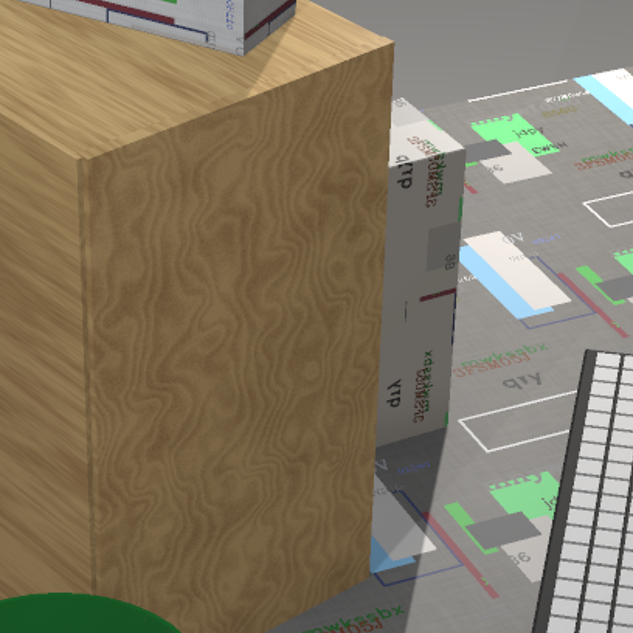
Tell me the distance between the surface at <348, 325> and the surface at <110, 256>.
~0.2 m
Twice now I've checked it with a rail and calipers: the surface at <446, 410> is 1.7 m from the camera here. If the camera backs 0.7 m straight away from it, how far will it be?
2.4 m
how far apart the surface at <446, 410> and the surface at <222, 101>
~0.45 m
